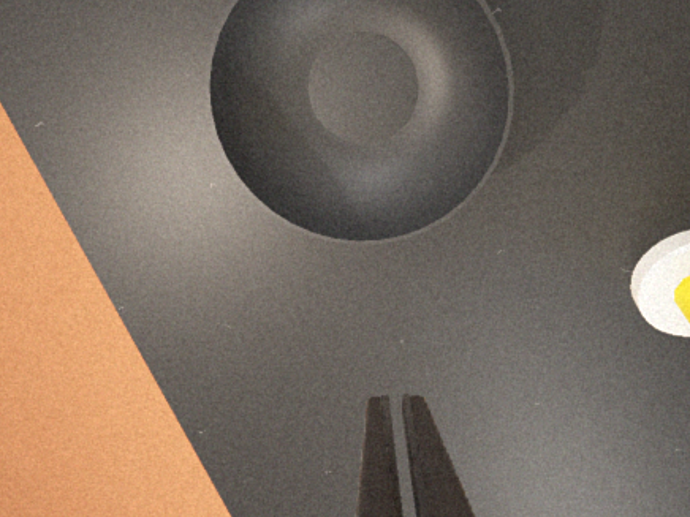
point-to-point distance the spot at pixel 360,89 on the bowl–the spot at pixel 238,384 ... 33 cm.
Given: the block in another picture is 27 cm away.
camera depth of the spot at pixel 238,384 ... 55 cm.
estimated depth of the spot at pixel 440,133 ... 37 cm.
